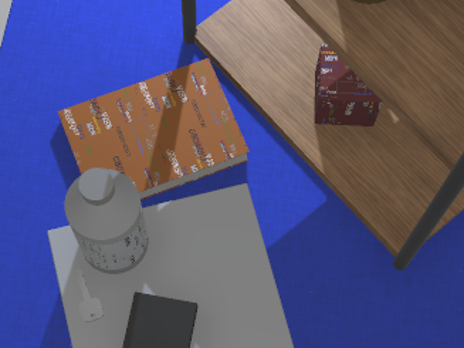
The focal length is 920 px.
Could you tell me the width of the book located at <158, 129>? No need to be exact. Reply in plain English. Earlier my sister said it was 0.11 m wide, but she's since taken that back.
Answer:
The physical width of the book located at <158, 129> comes out to 0.13 m.
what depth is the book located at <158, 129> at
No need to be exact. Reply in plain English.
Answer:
Measured from the camera, the book located at <158, 129> is 1.04 m away.
